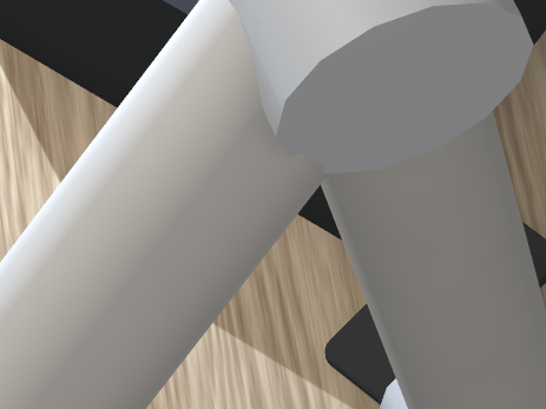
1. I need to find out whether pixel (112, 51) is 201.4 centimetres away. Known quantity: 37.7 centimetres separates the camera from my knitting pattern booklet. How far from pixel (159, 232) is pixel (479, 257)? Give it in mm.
214 mm
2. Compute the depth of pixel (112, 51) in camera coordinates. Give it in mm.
1852 mm
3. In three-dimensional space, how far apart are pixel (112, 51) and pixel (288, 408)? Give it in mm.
242 mm
